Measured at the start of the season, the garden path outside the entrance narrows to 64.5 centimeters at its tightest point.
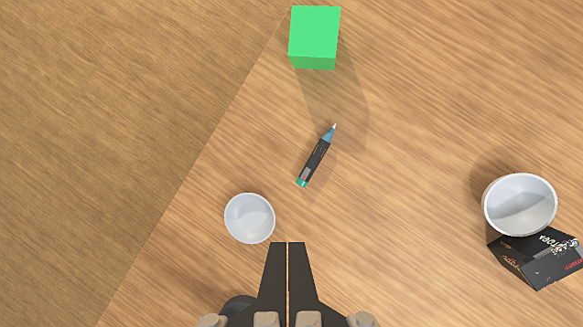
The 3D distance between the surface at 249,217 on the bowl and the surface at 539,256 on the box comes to 36 centimeters.
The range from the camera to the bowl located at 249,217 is 38.4 centimeters.
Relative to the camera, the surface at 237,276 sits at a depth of 40.4 centimeters.
